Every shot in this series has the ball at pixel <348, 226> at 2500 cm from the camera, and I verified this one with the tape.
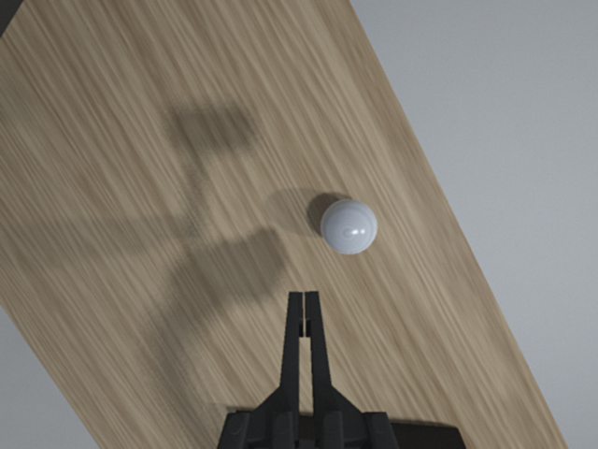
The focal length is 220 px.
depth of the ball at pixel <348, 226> I think there's been a mix-up: it looks like 13.9 cm, not 2500 cm.
